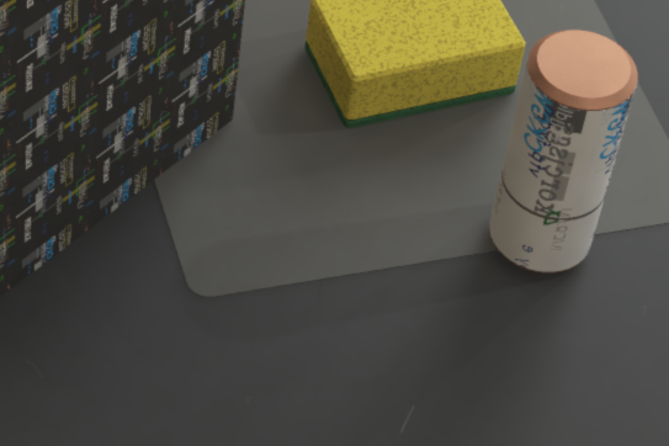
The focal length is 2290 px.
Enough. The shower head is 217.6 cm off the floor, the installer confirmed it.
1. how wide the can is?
5.2 cm.
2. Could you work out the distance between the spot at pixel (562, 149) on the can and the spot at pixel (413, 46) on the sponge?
14.7 cm.
